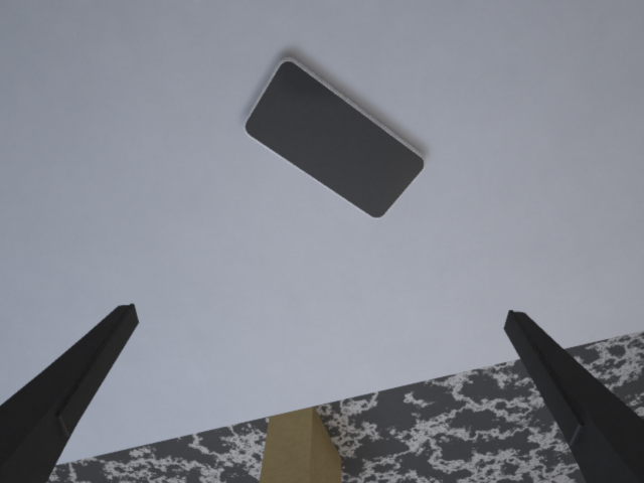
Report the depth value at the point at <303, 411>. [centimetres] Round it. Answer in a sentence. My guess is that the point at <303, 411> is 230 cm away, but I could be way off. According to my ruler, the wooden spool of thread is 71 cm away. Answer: In camera coordinates, the point at <303, 411> has a depth of 179 cm.
